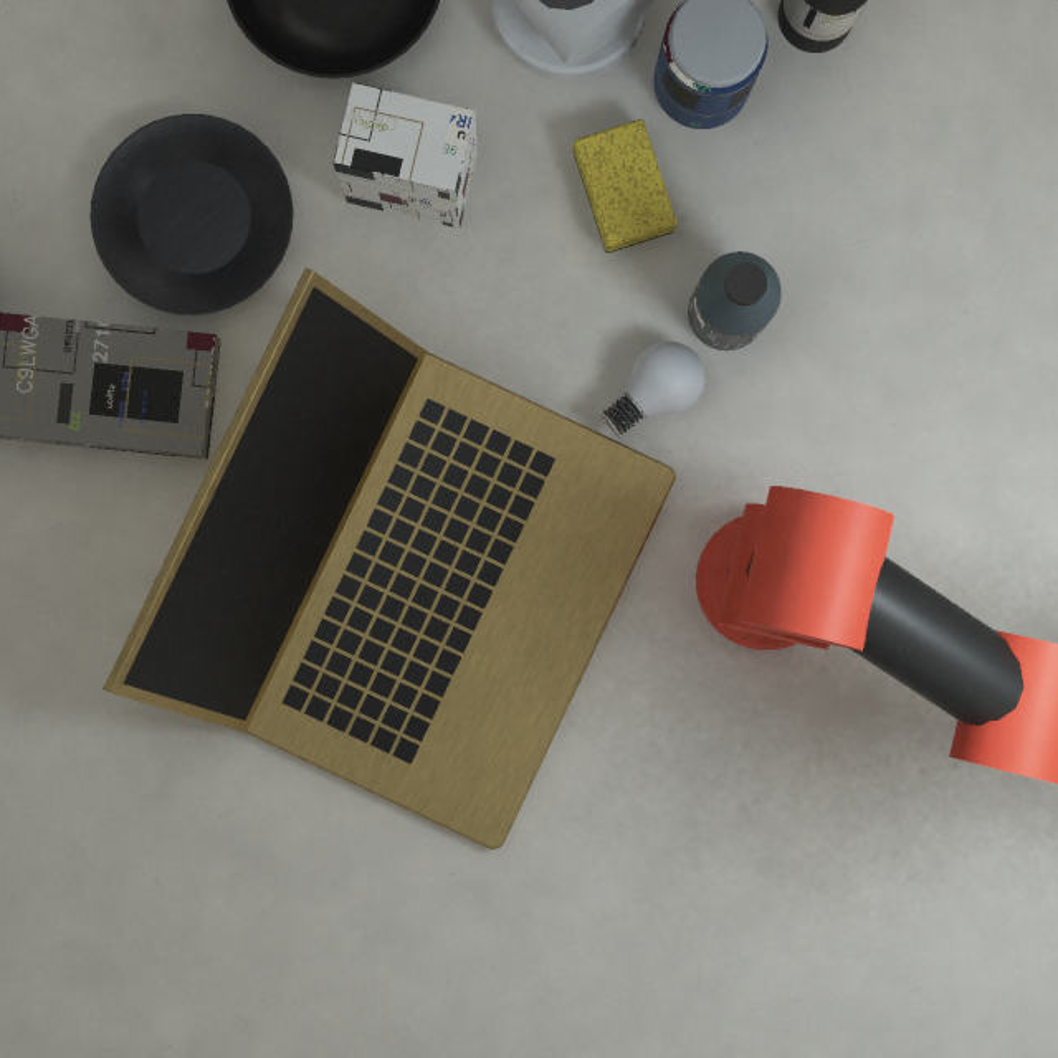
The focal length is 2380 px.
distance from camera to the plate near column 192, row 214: 1.88 meters
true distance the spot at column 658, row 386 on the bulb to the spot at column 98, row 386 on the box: 0.43 meters
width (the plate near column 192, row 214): 0.16 meters
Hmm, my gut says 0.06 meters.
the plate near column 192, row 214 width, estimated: 0.16 meters
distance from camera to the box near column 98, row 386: 1.84 meters
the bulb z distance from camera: 1.82 meters
